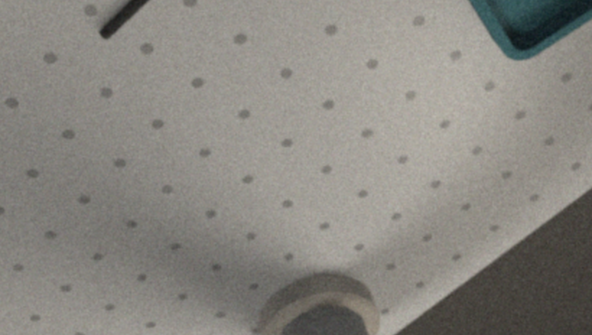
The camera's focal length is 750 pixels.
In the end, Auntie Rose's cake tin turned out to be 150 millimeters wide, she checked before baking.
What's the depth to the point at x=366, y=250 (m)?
Looks like 0.536 metres.
